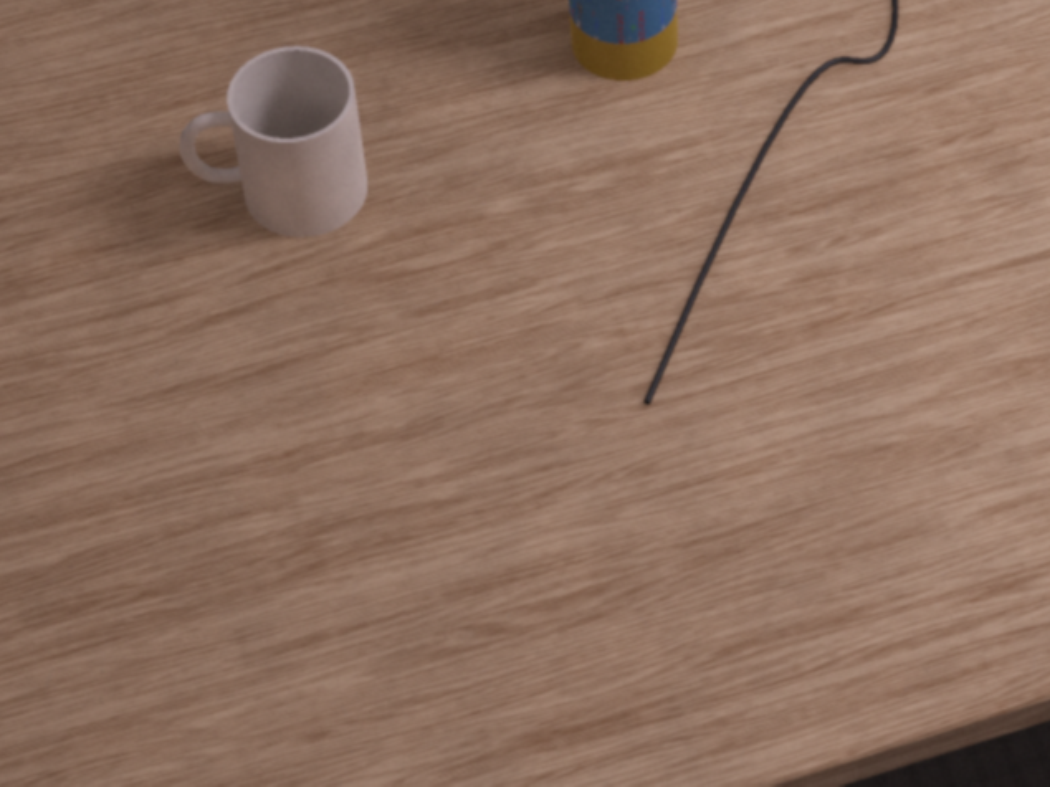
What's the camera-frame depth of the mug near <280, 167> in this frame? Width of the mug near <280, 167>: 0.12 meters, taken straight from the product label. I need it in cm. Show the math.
True span ~ 12.0 cm (given)
Edges: (230, 83), (360, 206)
Span in the image = sqrt((360 - 230)**2 + (206 - 83)**2) = 179 px
Focal length ~ 3530 px
Depth = focal length * true span / span in the image = 3530 * 12.0 / 179 = 236.6 cm
